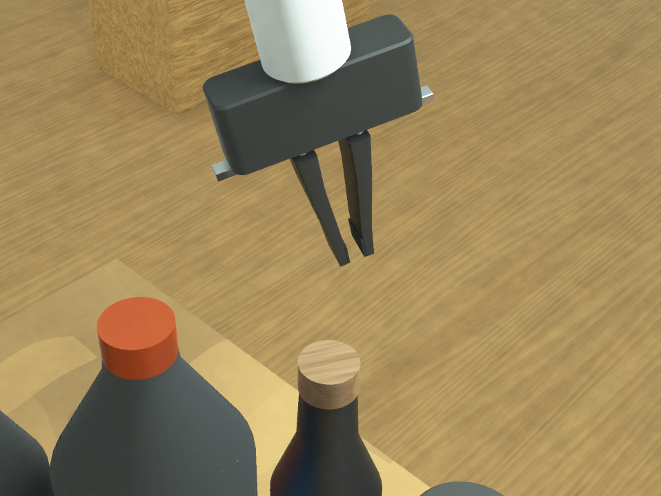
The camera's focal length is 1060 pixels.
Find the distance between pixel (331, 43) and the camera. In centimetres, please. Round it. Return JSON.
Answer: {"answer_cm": 54}
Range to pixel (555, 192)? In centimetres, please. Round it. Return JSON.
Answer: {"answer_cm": 235}
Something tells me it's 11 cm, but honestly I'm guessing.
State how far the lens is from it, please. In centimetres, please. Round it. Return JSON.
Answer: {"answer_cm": 235}
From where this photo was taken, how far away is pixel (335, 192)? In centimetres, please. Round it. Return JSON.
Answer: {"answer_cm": 234}
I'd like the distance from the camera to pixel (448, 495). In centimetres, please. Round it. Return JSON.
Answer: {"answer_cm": 59}
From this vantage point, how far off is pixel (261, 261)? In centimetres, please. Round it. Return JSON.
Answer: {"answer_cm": 215}
